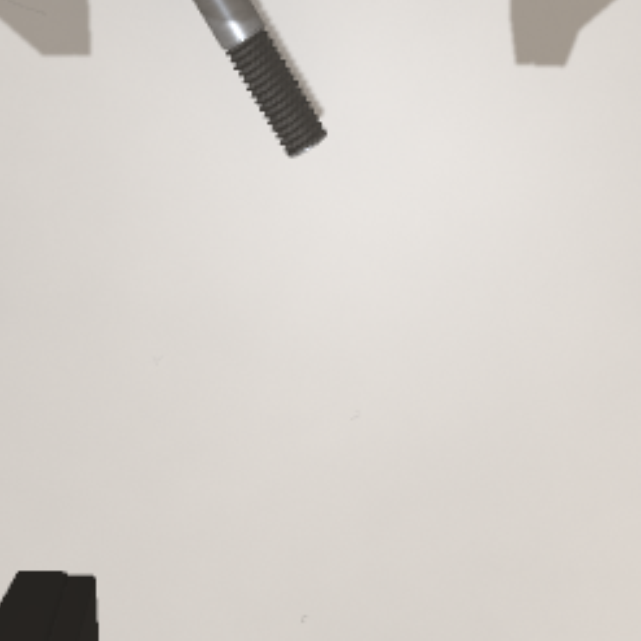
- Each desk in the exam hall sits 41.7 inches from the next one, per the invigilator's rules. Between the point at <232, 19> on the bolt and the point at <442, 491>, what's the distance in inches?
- 3.8 inches
